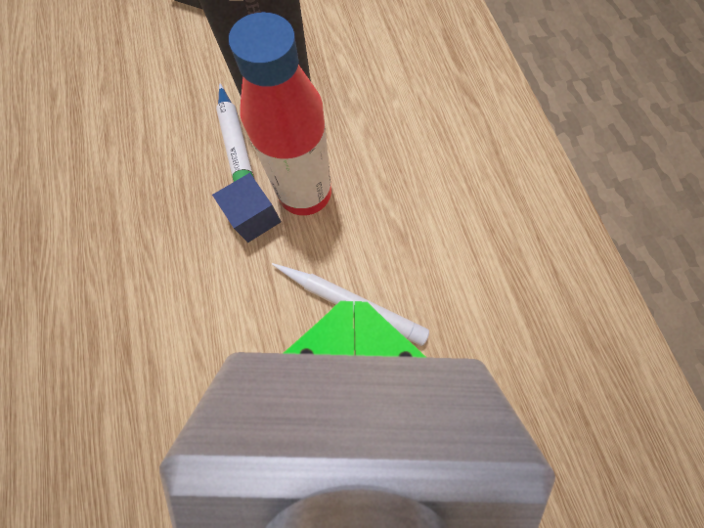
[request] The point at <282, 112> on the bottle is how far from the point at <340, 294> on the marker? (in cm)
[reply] 13 cm
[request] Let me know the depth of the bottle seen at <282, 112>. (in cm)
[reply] 16 cm
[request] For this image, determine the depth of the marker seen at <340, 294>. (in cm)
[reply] 24 cm
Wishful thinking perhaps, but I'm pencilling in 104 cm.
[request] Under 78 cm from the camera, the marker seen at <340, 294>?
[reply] Yes
